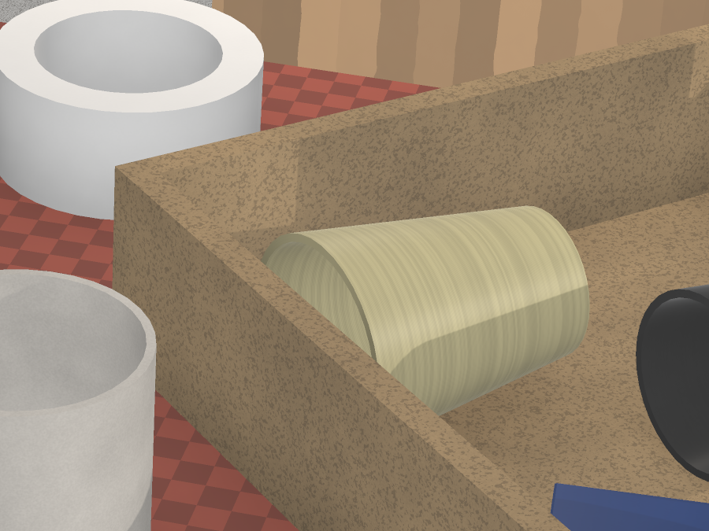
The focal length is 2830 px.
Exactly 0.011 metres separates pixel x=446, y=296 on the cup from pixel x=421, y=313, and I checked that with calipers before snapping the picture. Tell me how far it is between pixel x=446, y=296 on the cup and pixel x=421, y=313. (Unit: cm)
1.1
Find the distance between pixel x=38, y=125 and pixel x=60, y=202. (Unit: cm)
2.8
